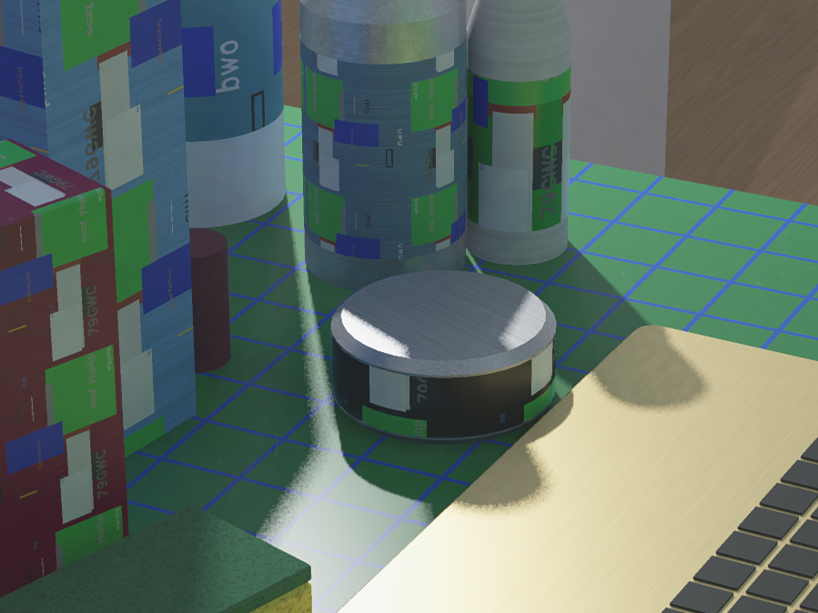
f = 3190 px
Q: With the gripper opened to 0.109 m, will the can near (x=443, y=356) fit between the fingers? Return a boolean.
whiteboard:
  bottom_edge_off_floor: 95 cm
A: True
